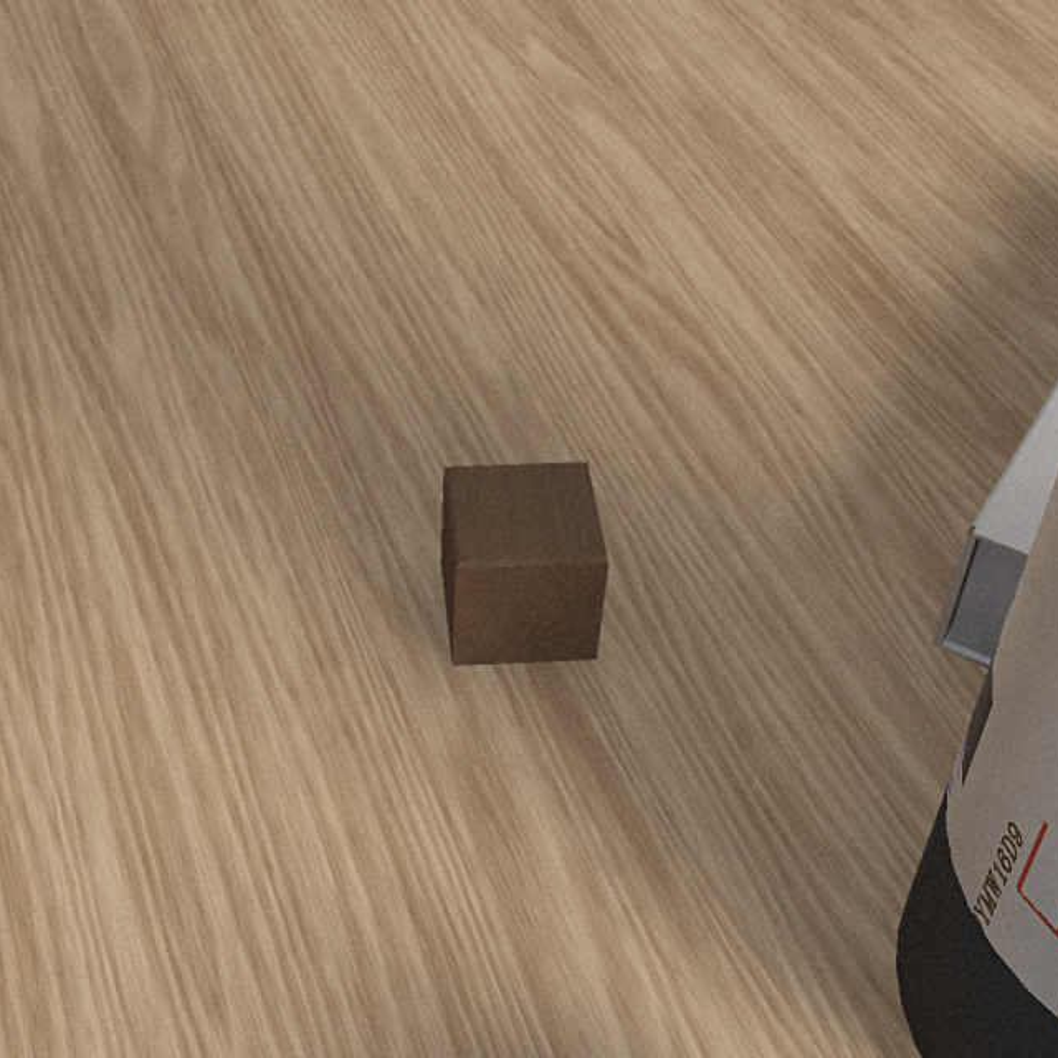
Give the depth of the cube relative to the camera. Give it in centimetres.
33.1 centimetres.
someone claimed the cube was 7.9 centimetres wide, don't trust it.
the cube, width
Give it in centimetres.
3.3 centimetres.
